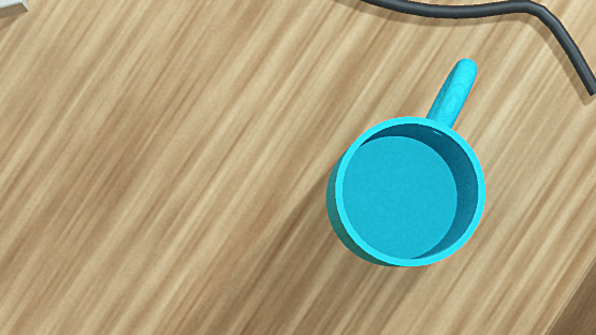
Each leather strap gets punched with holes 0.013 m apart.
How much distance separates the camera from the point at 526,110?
1.05 m
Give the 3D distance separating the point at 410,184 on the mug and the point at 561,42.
0.1 m
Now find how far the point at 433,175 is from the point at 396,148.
0.022 m
